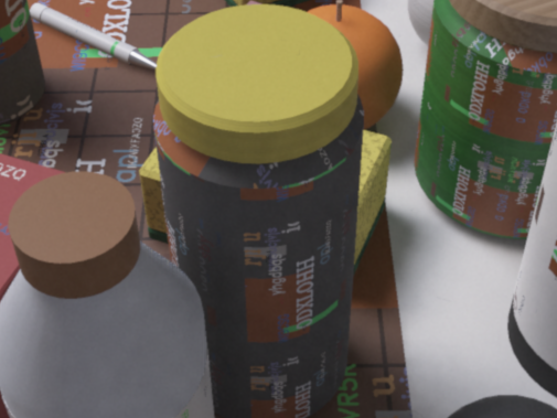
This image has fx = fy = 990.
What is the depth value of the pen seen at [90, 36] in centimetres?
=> 50.6
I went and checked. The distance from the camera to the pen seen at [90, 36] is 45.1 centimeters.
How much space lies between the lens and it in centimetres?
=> 45.1
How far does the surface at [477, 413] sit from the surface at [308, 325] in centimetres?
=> 5.2
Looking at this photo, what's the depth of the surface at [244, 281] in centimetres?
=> 26.1
